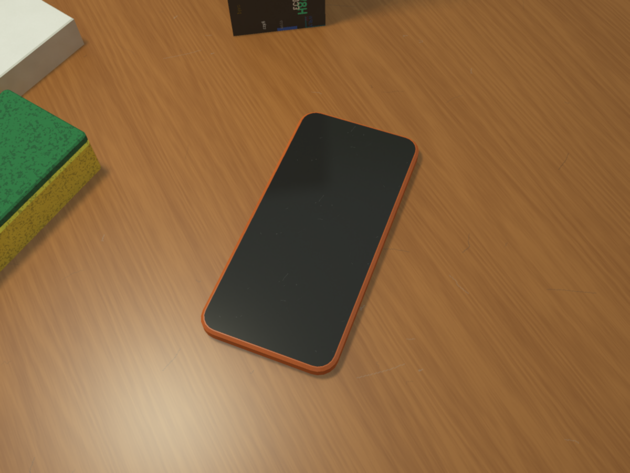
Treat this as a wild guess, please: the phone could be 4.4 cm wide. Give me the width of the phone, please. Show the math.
Depth ≈ 38.4 cm
Edge pixels: (251, 214), (376, 263)
Size in the image = √((376 − 251)² + (263 − 214)²) = 134 px
Focal length ≈ 720 px
Real size = depth × size in the image ÷ focal length = 38.4 × 134 ÷ 720 = 7.1 cm
